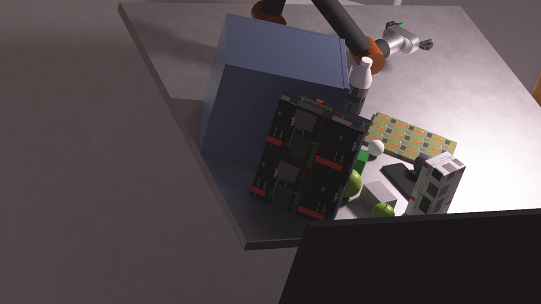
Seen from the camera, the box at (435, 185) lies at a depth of 392 cm.
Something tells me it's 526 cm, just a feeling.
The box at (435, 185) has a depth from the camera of 392 cm.
